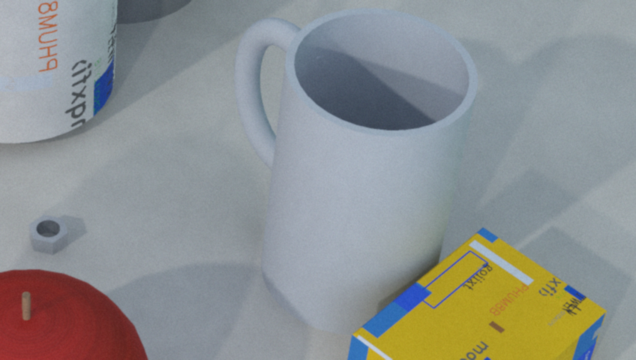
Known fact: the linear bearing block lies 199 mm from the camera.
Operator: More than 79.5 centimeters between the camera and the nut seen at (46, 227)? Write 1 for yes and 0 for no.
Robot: 0
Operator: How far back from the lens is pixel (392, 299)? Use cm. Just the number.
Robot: 64.7
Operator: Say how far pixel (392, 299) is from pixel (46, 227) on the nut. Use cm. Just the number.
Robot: 13.3
